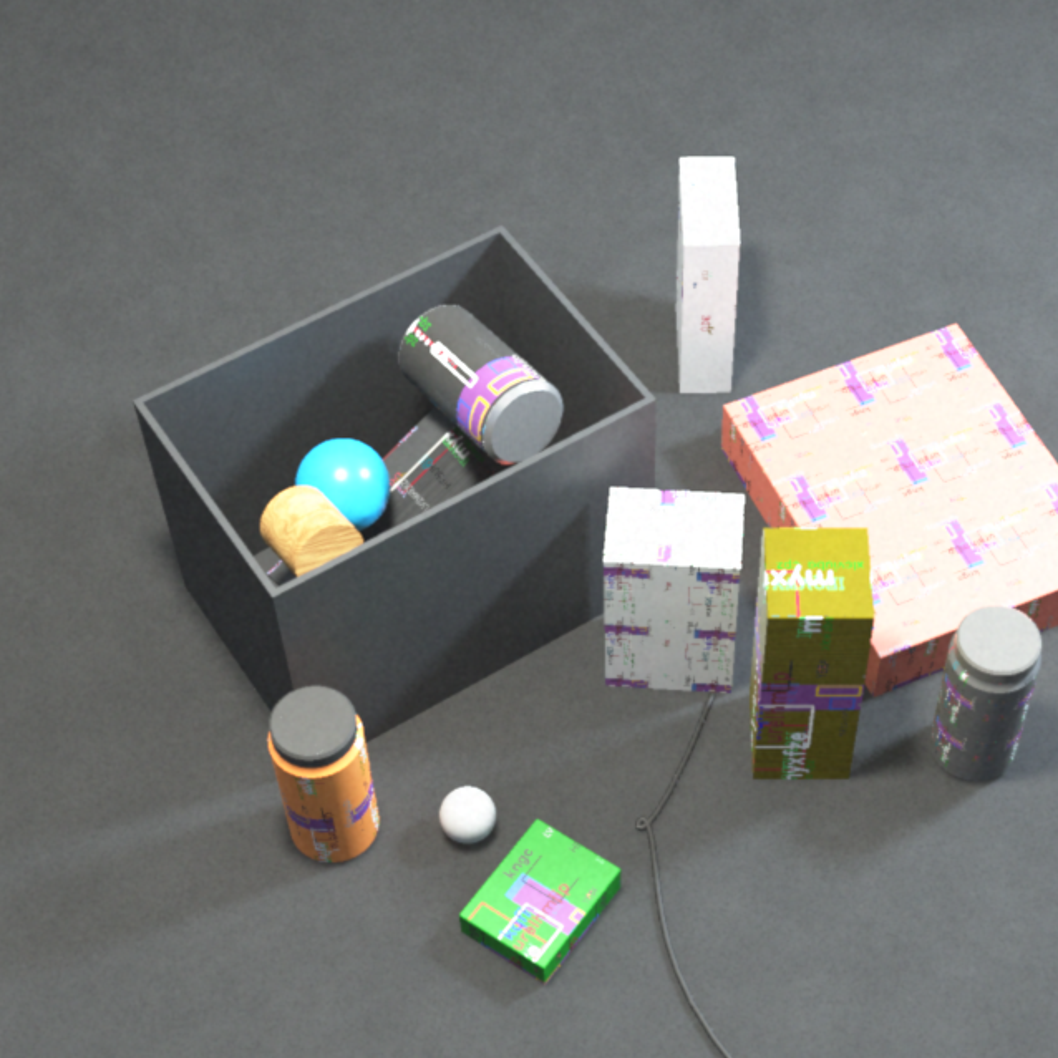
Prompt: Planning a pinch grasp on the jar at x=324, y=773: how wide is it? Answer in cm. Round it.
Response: 6

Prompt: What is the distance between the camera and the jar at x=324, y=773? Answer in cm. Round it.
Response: 148

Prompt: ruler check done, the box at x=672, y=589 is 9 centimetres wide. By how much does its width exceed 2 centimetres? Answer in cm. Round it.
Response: 7

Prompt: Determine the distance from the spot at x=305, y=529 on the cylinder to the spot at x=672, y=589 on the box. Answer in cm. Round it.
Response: 25

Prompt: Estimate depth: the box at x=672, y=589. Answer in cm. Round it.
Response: 151

